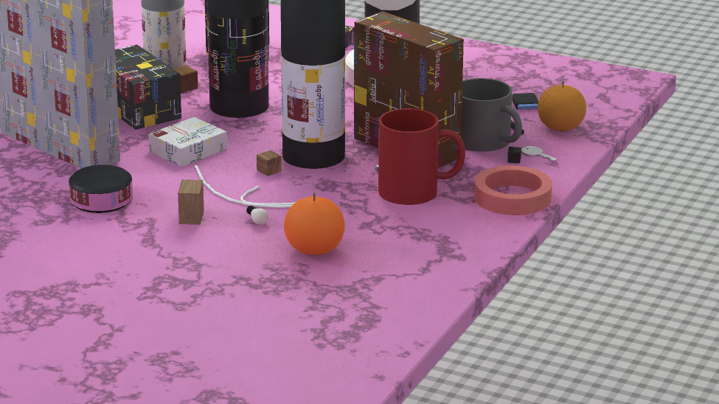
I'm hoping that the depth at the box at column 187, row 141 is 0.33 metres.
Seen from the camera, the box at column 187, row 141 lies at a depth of 2.89 metres.
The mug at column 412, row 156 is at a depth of 2.73 metres.
